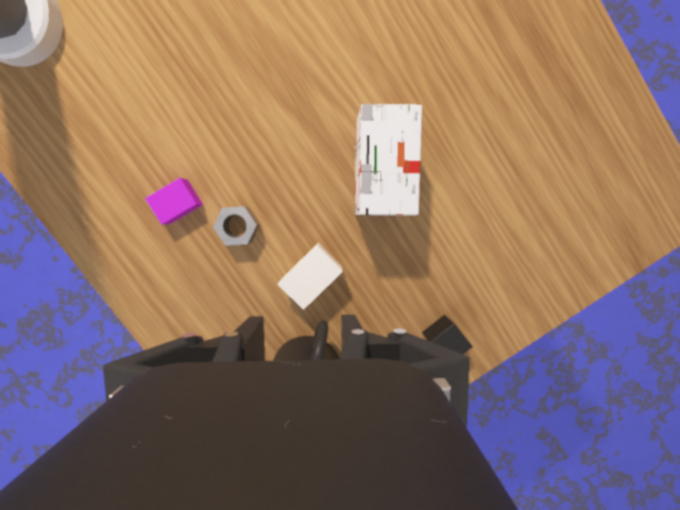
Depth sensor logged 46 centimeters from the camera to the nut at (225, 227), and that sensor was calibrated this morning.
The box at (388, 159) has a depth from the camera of 38.4 centimeters.
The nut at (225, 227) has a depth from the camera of 46 centimeters.
